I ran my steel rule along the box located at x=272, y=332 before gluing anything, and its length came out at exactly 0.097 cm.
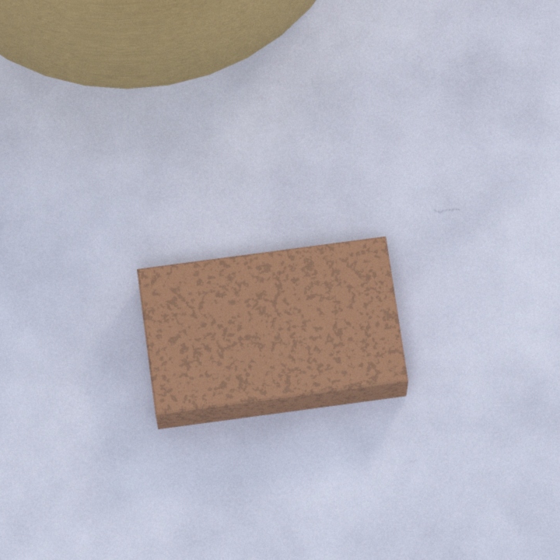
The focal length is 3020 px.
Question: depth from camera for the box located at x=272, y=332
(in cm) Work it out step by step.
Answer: 0.097 cm can't be right, so I'll go by the picture.
True span ~ 9.7 cm
Opposite edges: (147, 349), (398, 315)
Span in pixels = sqrt((398 - 147)**2 + (349 - 315)**2) = 253 px
Distance from the camera = focal length * true span / span in pixels = 3020 * 9.7 / 253 = 115.8 cm
